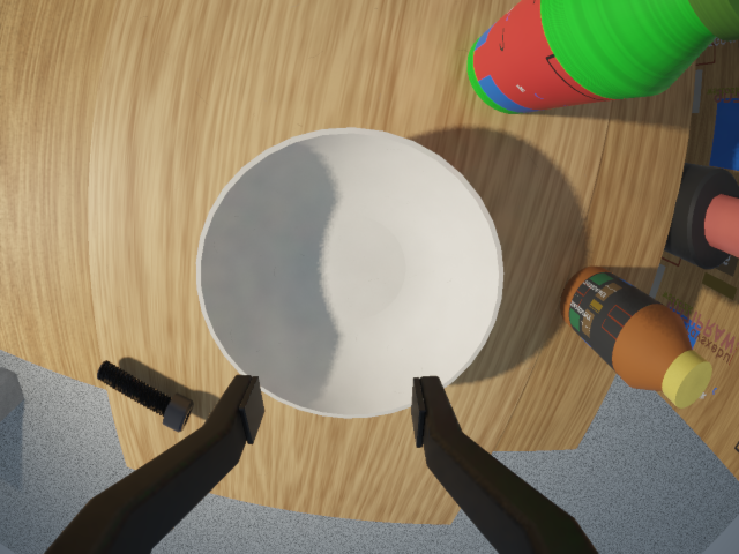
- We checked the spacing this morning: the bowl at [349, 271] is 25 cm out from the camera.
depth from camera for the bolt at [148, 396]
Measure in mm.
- ~266 mm
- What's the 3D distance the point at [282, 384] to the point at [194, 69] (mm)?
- ~221 mm
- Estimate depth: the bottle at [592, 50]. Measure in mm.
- ~92 mm
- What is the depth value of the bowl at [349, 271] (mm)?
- 250 mm
